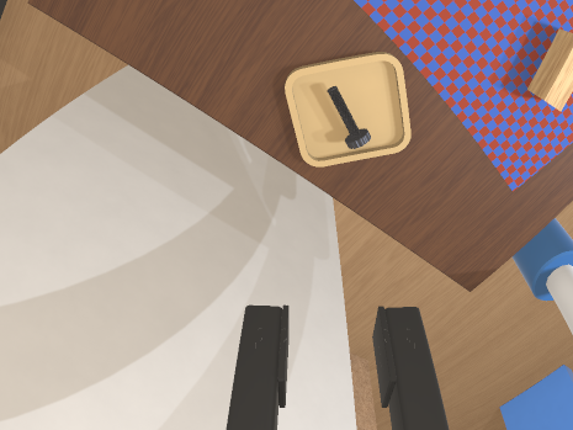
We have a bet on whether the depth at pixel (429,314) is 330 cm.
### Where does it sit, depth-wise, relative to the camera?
150.7 cm

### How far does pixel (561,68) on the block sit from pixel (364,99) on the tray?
19.2 cm

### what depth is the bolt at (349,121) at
35.9 cm

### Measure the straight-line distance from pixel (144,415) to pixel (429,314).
134.5 cm

